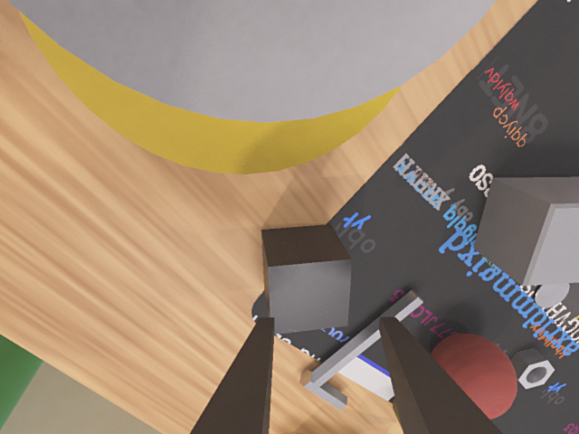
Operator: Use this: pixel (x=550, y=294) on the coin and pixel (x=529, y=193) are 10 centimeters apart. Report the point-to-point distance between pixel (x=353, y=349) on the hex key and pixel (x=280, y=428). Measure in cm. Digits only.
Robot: 8
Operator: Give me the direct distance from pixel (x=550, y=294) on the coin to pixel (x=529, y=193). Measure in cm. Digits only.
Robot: 10
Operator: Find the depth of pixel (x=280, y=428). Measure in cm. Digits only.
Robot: 24
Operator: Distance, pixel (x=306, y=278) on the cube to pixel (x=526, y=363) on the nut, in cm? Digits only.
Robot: 18
